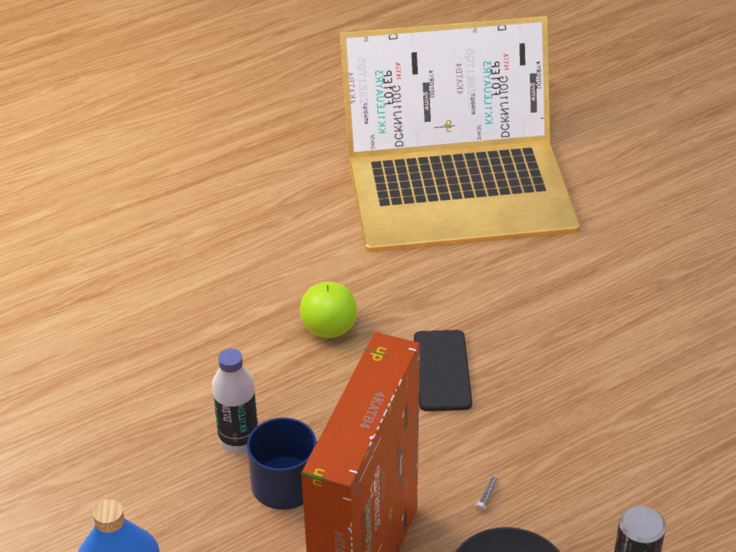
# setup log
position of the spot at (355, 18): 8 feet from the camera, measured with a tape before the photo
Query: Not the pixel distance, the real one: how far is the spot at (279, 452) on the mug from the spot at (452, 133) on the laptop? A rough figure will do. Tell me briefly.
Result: 2 feet
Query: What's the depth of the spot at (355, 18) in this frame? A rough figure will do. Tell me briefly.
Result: Using the given value, 8 feet.
